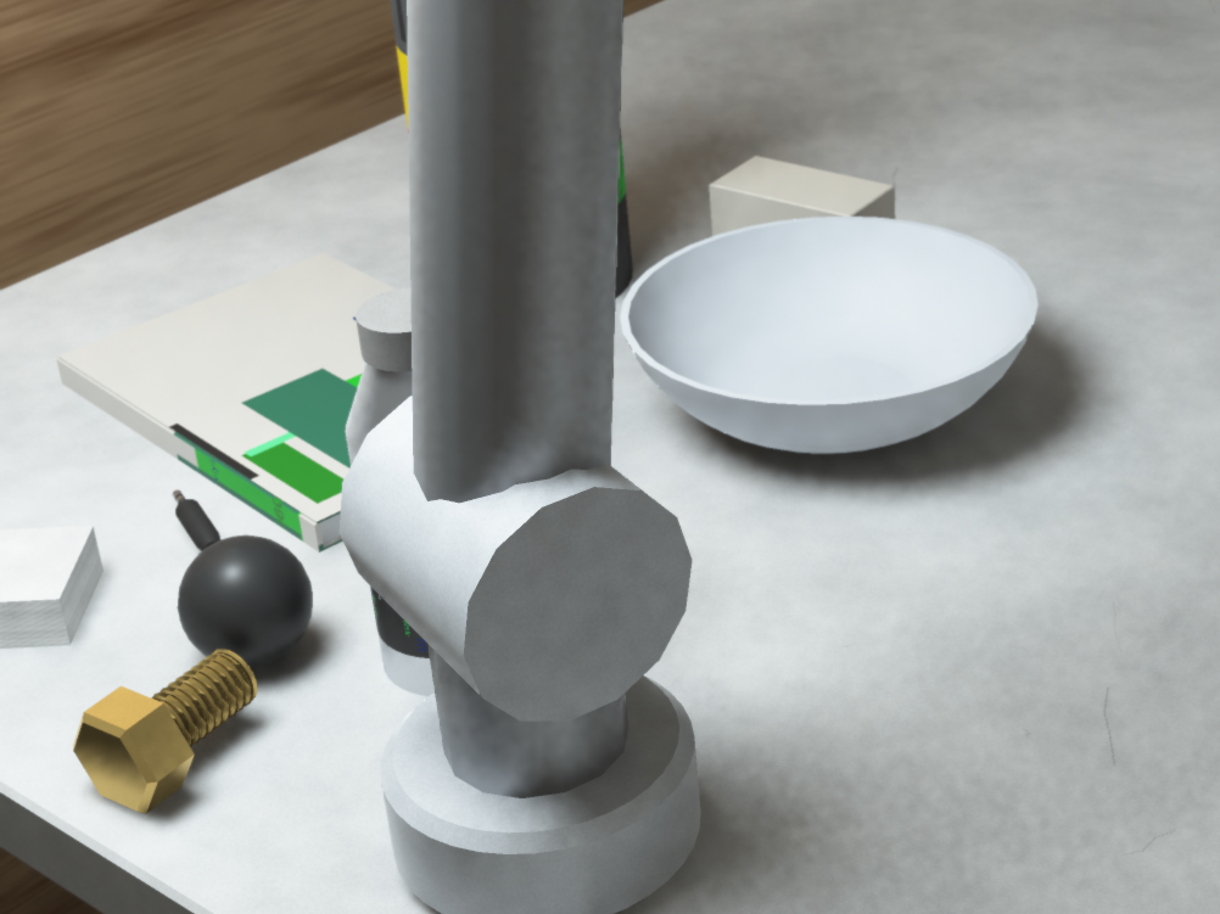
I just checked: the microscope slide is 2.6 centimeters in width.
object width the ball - 4.2 centimeters
